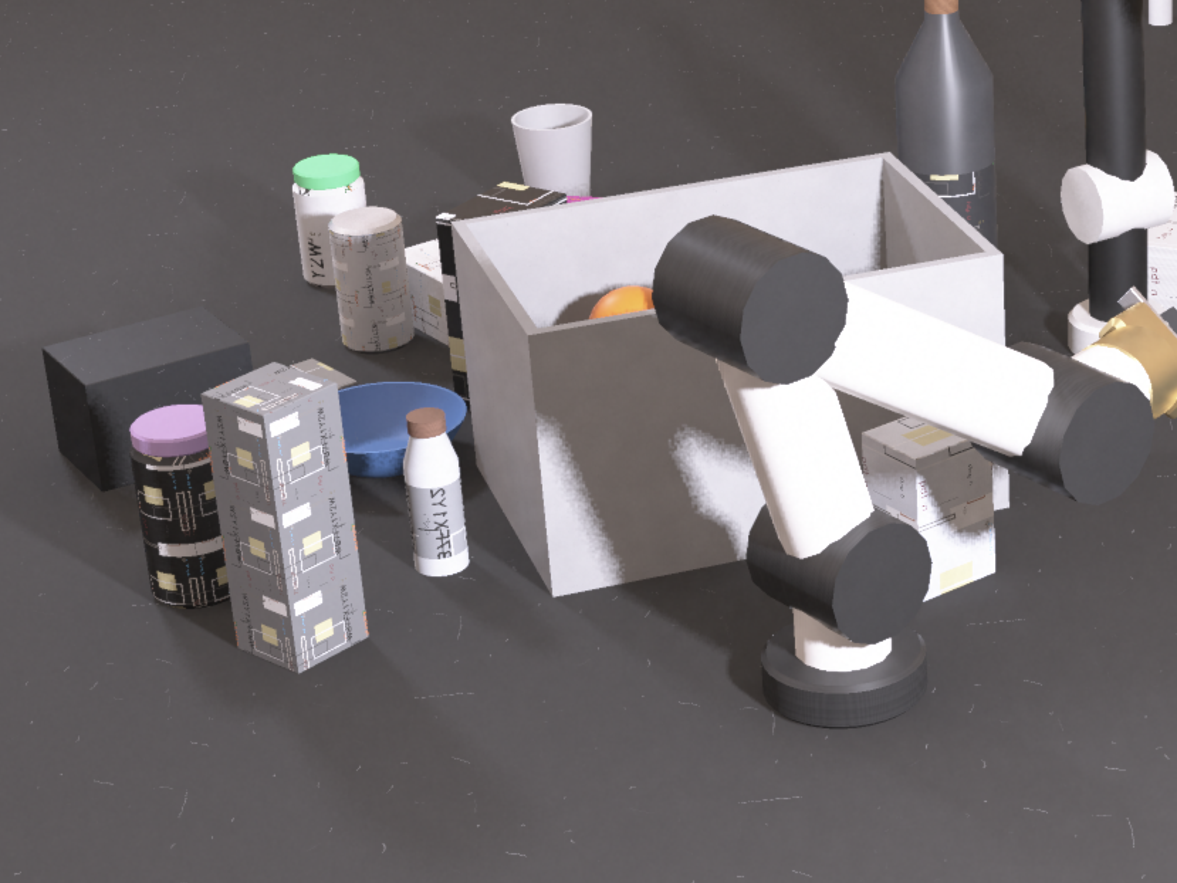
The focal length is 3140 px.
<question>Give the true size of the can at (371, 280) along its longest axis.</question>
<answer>0.13 m</answer>
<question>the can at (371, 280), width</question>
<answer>0.07 m</answer>
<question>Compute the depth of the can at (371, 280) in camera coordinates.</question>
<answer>2.84 m</answer>
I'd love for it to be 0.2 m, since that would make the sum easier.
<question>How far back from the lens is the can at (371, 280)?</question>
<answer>2.84 m</answer>
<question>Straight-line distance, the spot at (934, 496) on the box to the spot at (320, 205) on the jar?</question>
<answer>0.89 m</answer>
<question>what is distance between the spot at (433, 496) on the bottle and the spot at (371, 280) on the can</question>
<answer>0.46 m</answer>
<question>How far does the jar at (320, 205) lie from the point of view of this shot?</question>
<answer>2.98 m</answer>
